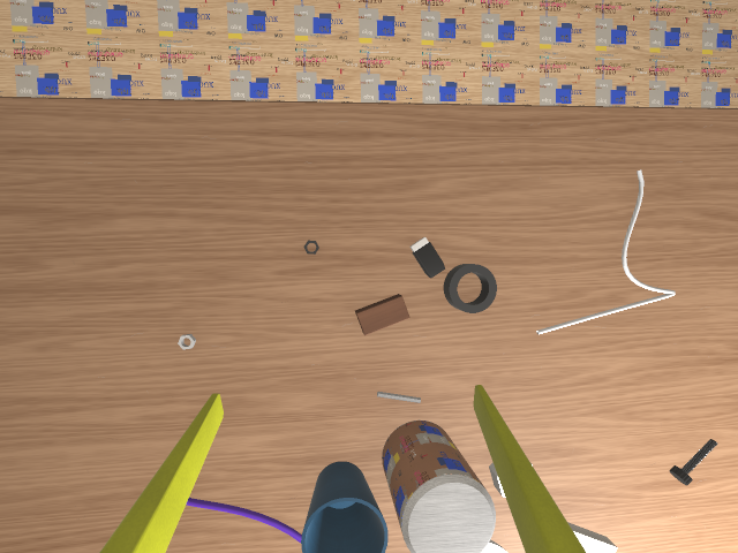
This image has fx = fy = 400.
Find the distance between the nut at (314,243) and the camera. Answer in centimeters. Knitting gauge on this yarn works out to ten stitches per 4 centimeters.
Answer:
38.9 centimeters.
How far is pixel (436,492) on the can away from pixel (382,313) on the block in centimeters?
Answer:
15.4 centimeters.
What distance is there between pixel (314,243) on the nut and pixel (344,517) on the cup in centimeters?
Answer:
26.7 centimeters.
